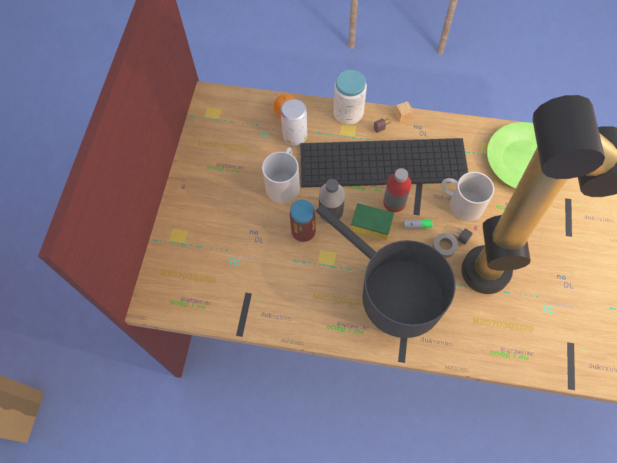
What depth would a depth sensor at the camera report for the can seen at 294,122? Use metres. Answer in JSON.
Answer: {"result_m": 1.493}
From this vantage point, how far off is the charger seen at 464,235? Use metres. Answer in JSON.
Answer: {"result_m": 1.45}
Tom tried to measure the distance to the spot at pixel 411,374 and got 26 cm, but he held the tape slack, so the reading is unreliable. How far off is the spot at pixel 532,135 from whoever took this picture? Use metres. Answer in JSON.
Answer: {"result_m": 1.585}
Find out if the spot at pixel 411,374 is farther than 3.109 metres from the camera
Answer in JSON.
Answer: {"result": false}
